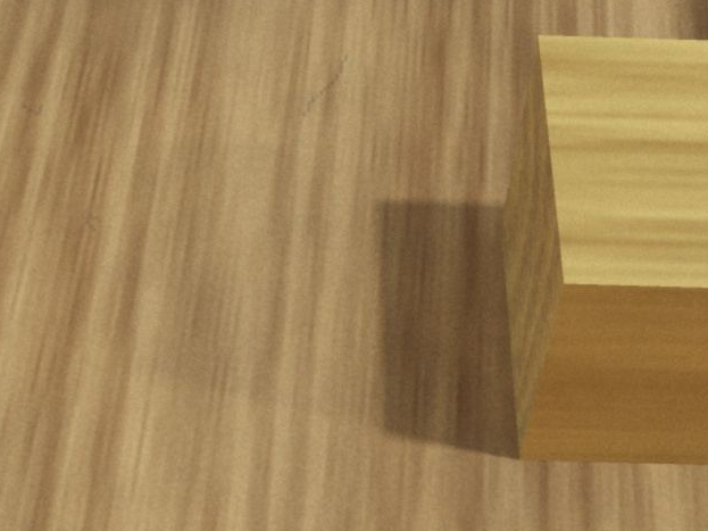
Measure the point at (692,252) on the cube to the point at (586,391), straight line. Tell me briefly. 1.1 in
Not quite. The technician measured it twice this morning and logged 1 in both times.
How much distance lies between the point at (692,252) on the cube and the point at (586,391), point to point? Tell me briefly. That's given as 1 in.
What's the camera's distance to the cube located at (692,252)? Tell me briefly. Depth: 8.2 in.
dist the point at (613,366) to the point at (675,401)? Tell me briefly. It comes to 0.5 in.
